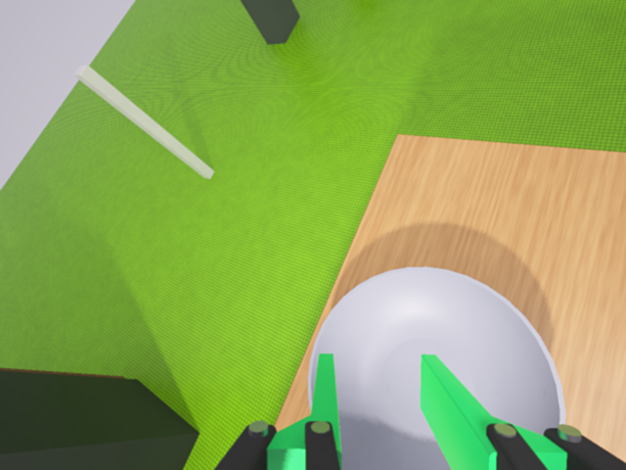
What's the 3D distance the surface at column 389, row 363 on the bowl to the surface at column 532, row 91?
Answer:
1475 millimetres
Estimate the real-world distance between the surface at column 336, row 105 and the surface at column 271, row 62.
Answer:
727 millimetres
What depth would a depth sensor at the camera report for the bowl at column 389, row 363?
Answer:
320 millimetres
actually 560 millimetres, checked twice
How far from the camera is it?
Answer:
560 millimetres
